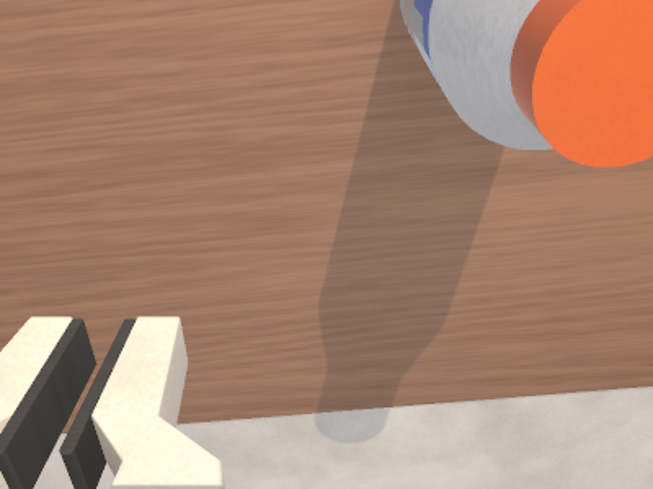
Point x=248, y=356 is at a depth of 260 mm.
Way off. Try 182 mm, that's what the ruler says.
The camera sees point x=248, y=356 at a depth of 182 mm.
